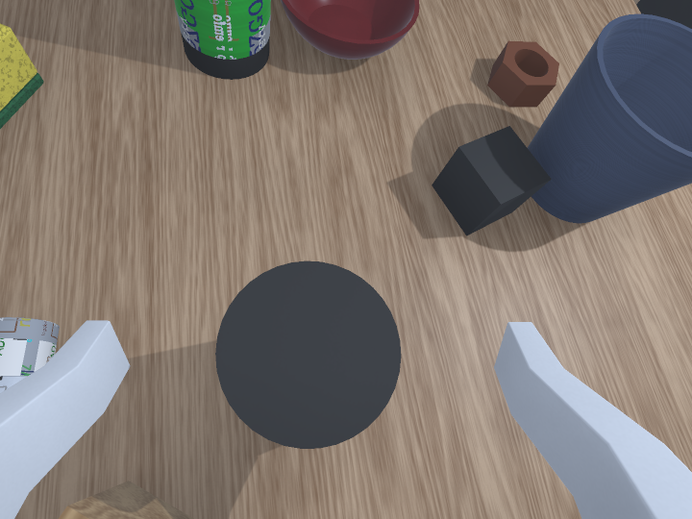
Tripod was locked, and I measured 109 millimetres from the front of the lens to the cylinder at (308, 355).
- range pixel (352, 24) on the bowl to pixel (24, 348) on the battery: 261 millimetres
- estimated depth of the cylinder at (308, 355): 109 millimetres
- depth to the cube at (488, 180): 206 millimetres
